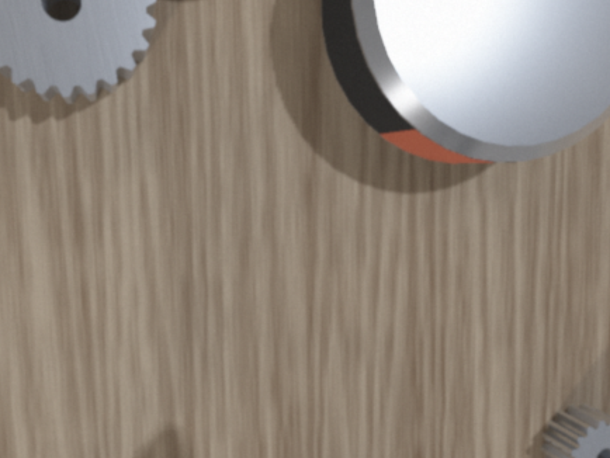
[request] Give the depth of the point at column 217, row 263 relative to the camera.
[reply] roughly 7.9 inches
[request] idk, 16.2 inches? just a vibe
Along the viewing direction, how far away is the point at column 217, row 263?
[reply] roughly 7.9 inches
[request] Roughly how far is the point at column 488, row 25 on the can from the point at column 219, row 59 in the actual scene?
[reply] roughly 2.8 inches
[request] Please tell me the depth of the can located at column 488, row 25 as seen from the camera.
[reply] roughly 7.1 inches
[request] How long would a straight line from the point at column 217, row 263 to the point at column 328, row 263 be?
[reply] roughly 1.3 inches
